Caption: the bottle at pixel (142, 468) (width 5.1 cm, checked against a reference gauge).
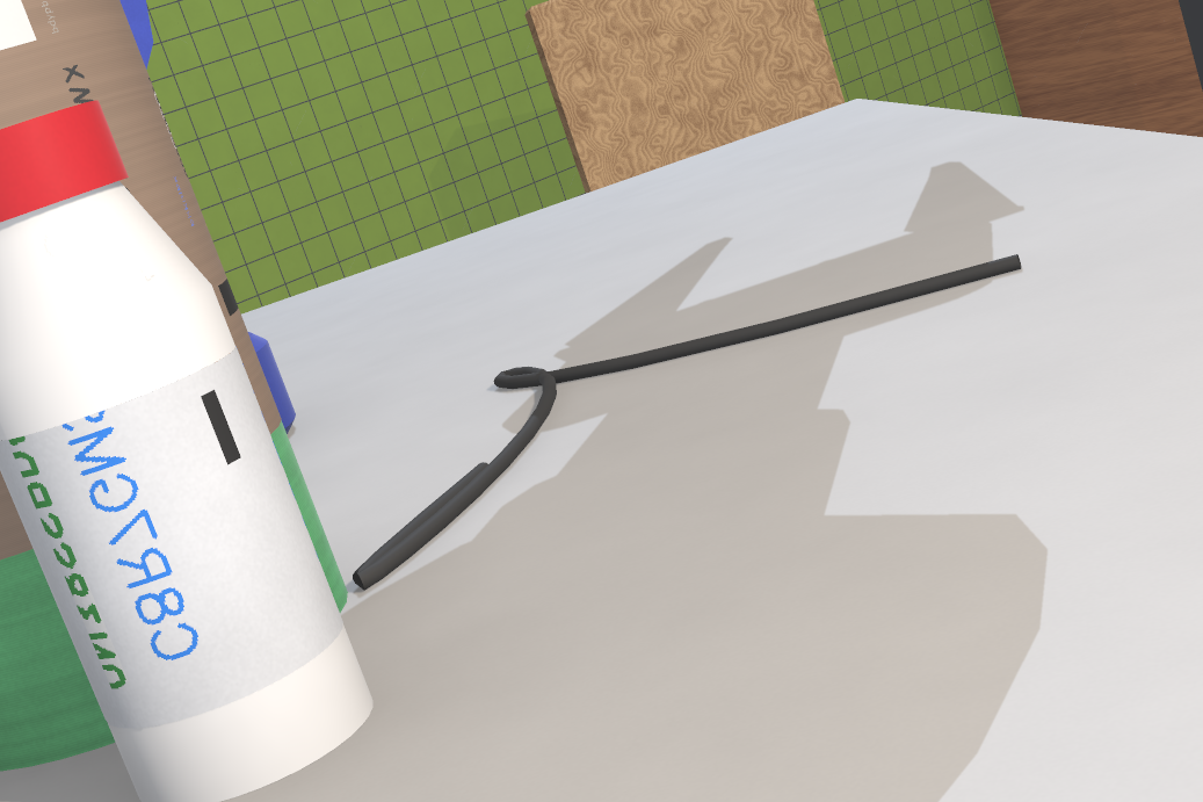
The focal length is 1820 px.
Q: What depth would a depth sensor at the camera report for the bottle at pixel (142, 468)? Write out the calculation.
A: Real size = 5.1 cm (given)
Endpoints: (14, 503), (259, 406)
Size in pixels = √((259 − 14)² + (503 − 406)²) = 264 px
Depth = focal length × real size / size in pixels = 1820 × 5.1 / 264 = 35.2 cm
